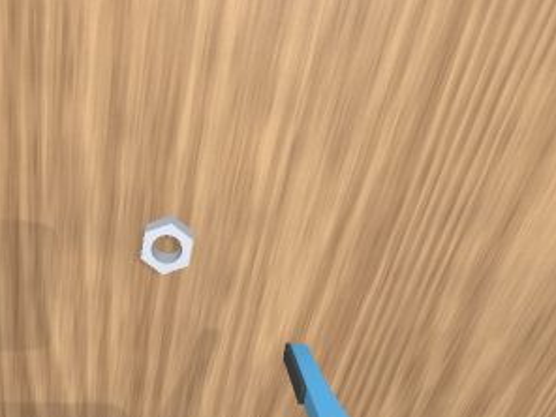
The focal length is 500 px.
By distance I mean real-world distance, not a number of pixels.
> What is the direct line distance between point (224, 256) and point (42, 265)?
Estimated: 7.8 centimeters.
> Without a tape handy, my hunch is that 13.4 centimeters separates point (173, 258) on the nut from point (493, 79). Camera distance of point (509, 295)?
The camera is 23.7 centimeters from point (509, 295).
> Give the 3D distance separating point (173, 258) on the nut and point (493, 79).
Approximately 12.8 centimeters.
